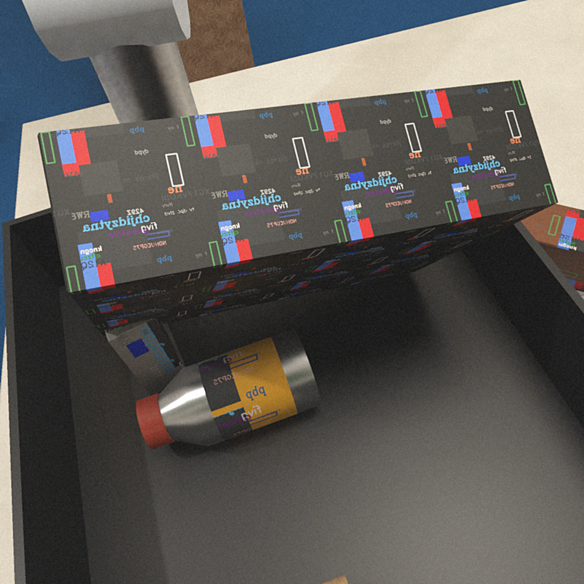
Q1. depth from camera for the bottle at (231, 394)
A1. Looks like 312mm.

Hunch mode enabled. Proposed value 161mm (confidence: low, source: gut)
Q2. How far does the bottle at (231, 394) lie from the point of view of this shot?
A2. It's roughly 312mm from the lens.

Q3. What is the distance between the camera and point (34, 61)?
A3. I'd say 2348mm.

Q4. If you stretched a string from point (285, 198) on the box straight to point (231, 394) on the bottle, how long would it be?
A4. About 133mm.

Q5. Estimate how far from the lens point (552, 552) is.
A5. 291mm, roughly.

